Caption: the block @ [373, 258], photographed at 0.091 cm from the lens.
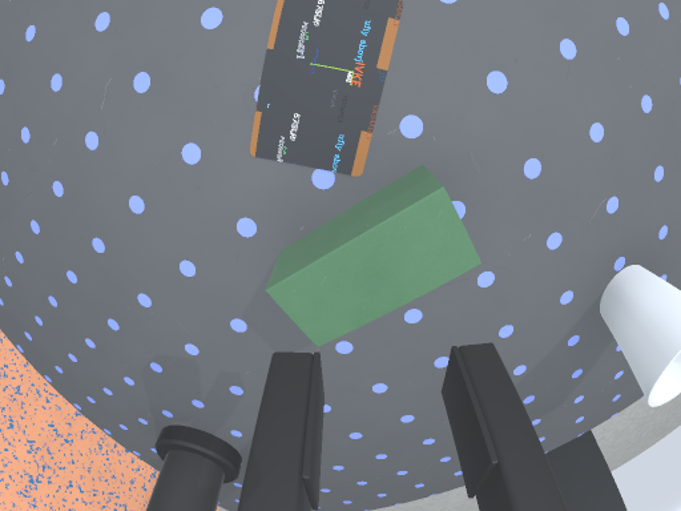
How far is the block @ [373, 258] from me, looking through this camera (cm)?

It looks closer to 12.9 cm, so I'd double-check that 0.091 cm.

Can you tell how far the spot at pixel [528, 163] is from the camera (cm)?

about 14.5 cm

